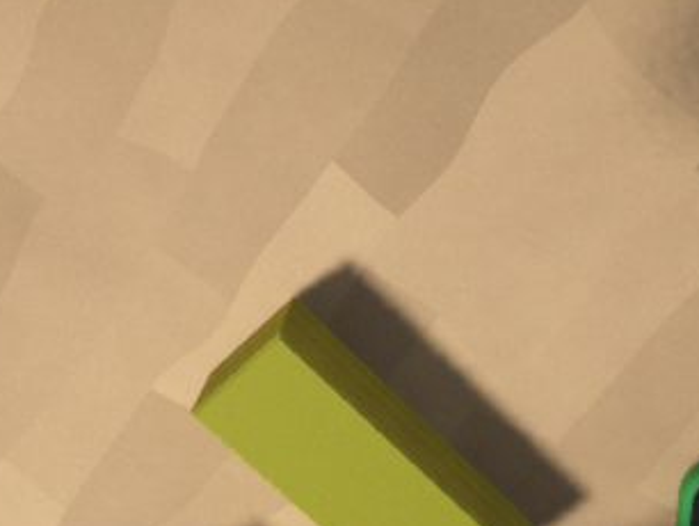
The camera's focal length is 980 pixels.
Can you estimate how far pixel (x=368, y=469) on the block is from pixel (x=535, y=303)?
5.8 cm
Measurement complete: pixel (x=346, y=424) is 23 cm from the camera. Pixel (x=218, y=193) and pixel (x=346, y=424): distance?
6.3 cm
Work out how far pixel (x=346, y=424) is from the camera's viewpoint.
23 cm
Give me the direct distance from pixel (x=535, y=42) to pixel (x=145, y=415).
13.7 cm
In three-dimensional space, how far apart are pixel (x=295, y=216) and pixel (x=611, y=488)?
11 cm
